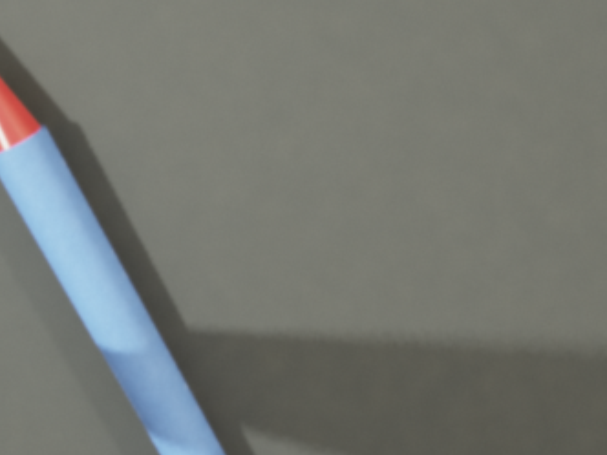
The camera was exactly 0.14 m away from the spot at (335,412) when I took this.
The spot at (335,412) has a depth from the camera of 0.14 m.
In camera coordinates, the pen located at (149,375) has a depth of 0.13 m.
